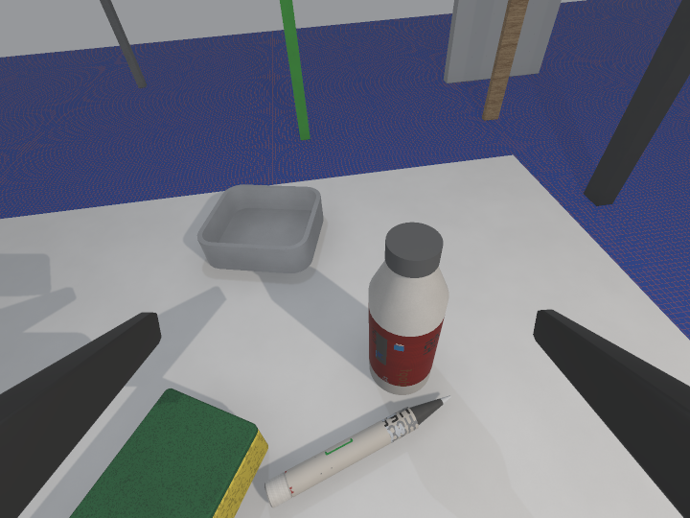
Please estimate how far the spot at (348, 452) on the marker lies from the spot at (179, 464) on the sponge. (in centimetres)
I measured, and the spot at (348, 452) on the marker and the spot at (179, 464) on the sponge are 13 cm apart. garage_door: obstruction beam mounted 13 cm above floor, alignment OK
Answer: 13 cm
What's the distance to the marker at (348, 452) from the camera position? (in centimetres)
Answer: 29 cm
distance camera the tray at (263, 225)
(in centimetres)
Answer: 53 cm
